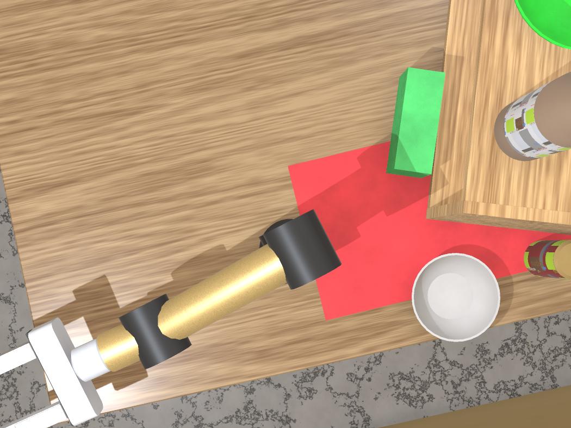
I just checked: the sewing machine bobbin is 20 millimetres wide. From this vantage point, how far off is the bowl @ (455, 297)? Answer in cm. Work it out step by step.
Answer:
Actual size ≈ 12.4 cm
Edges: (416, 277), (495, 317)
Apparent size = √((495 − 416)² + (317 − 277)²) = 89 px
Focal length ≈ 890 px
Depth = focal length × actual size / apparent size = 890 × 12.4 / 89 = 124.0 cm
